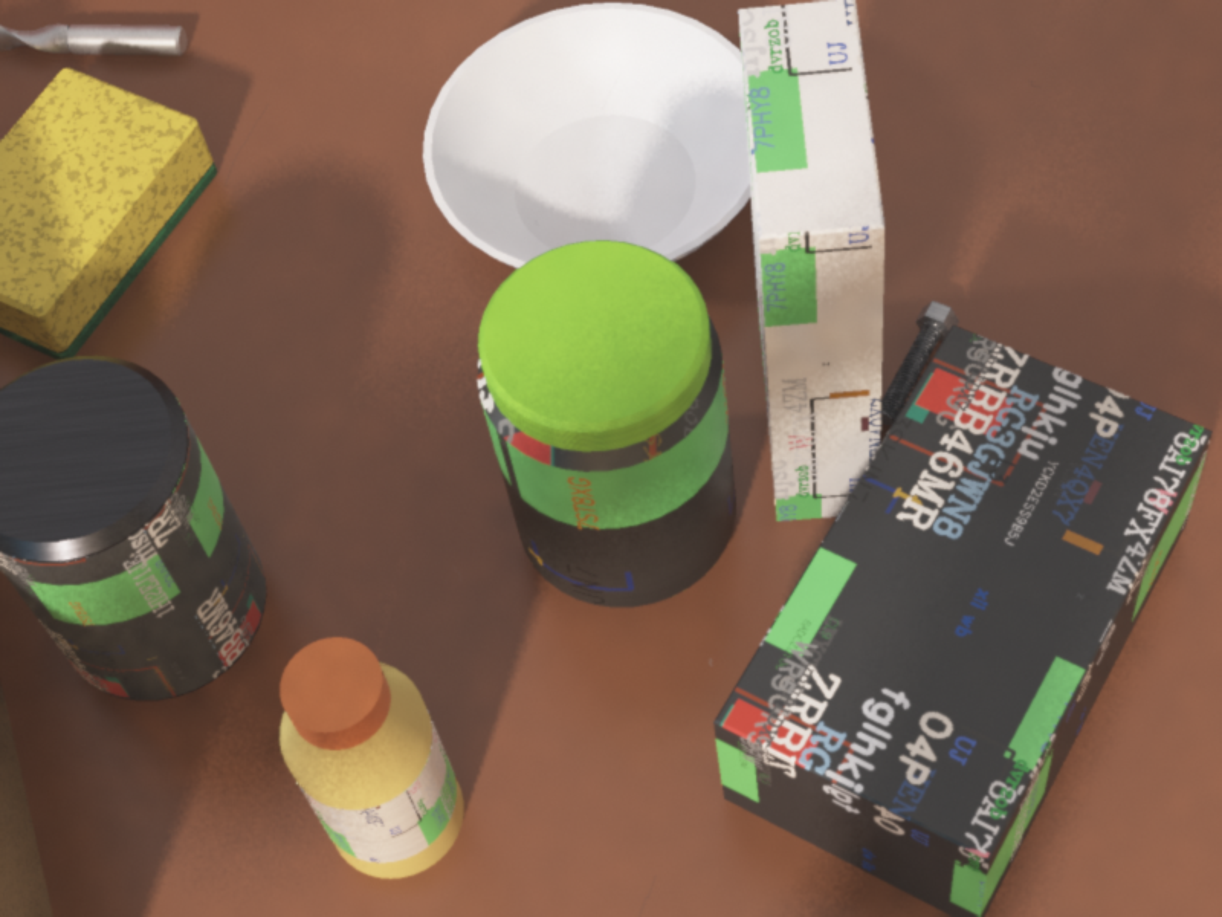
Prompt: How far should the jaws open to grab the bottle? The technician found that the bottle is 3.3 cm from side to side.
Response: 3.3 cm

